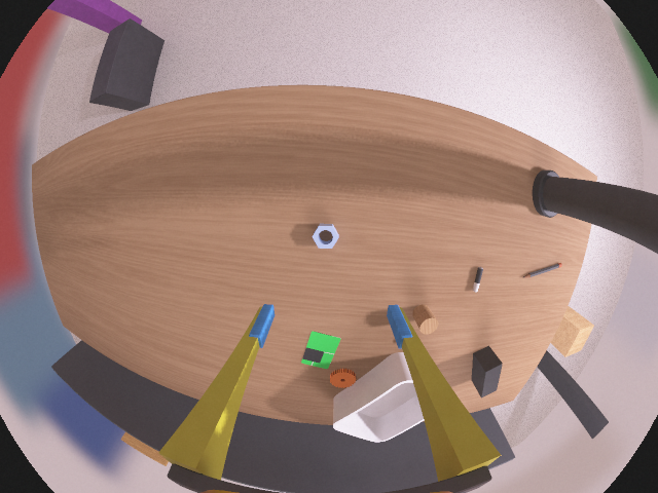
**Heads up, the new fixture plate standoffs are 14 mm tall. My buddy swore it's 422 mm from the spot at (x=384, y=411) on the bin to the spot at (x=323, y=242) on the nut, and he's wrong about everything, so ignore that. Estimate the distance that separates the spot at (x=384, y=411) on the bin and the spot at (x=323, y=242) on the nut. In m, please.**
0.445 m.

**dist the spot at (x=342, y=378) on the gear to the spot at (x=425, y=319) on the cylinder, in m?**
0.206 m.

